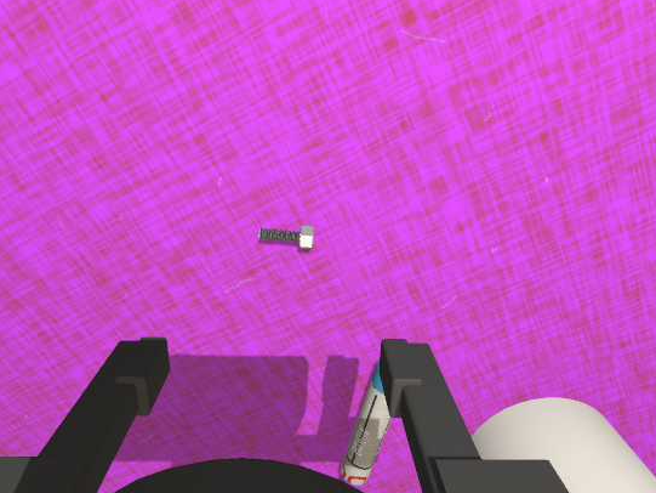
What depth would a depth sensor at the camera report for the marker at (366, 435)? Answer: roughly 0.224 meters
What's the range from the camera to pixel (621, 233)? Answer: roughly 0.203 meters
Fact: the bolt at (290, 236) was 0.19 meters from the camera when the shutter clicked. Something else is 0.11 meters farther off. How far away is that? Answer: 0.3 meters
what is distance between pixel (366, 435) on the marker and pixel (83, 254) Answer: roughly 0.166 meters
